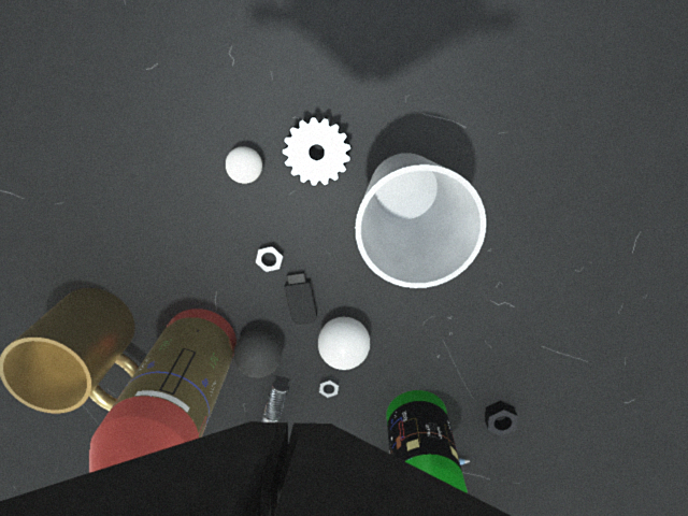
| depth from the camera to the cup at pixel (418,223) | 379 millimetres. |
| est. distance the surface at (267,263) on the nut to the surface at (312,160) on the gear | 98 millimetres. |
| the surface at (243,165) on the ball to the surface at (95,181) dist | 125 millimetres. |
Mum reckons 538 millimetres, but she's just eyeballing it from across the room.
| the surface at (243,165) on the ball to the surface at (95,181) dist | 125 millimetres. |
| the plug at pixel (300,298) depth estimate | 412 millimetres. |
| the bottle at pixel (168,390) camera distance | 329 millimetres. |
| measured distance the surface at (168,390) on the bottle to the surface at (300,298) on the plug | 127 millimetres. |
